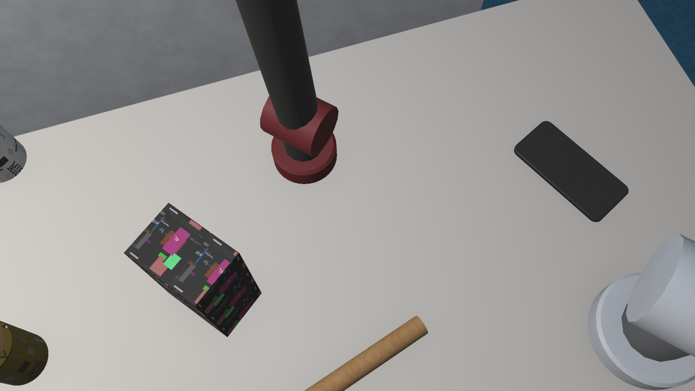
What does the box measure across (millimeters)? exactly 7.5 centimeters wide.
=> 75
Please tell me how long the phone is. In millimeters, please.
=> 156
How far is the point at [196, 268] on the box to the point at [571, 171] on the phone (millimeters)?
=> 542
